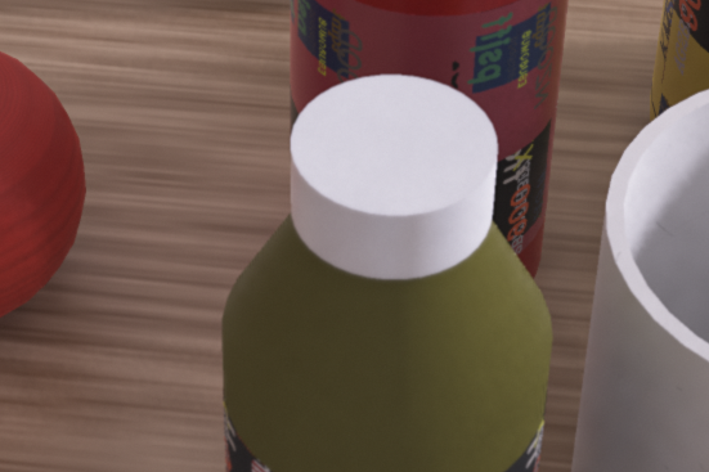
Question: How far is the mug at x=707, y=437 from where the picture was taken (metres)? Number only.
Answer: 0.382

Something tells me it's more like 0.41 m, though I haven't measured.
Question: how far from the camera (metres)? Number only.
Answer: 0.382

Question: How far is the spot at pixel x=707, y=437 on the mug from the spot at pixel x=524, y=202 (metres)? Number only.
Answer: 0.101

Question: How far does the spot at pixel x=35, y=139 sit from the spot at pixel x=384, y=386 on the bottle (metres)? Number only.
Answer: 0.139

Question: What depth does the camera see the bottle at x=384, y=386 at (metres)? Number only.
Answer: 0.343

